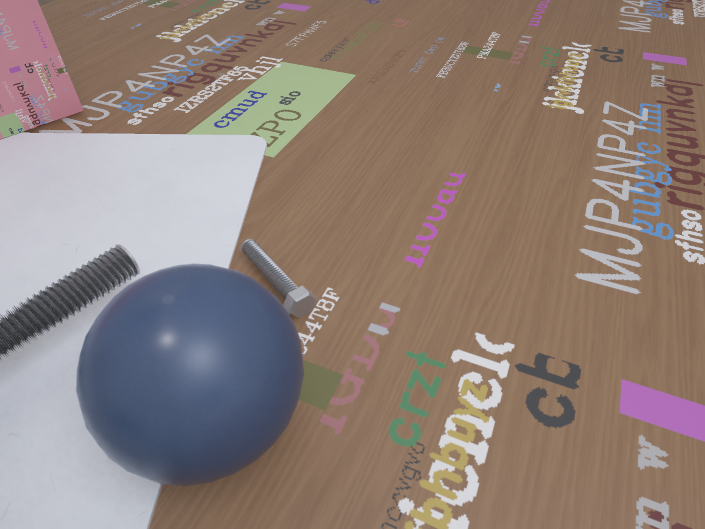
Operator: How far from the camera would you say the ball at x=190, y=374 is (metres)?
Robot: Measured from the camera, the ball at x=190, y=374 is 0.125 meters away.
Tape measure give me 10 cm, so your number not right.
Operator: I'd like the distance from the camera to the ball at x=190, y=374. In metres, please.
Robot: Seen from the camera, the ball at x=190, y=374 lies at a depth of 0.1 meters.
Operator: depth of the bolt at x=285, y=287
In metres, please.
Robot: The bolt at x=285, y=287 has a depth from the camera of 0.174 meters.
